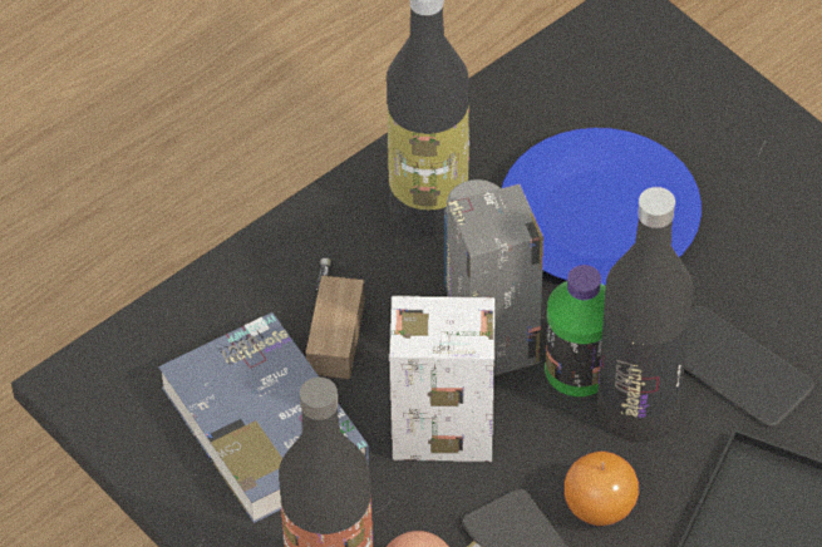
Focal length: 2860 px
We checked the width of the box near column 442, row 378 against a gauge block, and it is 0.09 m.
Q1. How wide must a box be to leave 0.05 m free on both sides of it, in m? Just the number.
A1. 0.19

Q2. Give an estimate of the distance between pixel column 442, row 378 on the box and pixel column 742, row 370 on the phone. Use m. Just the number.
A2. 0.32

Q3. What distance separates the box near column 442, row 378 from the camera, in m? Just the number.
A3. 2.54

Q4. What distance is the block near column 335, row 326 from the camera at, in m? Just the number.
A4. 2.69

